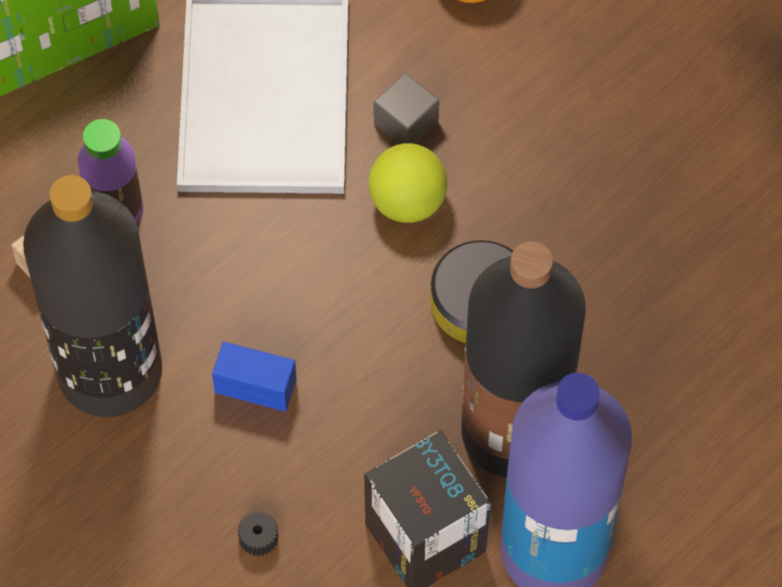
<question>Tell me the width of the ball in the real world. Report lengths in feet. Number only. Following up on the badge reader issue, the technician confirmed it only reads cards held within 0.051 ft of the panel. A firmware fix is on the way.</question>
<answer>0.2</answer>
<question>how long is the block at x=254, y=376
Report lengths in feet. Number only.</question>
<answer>0.2</answer>
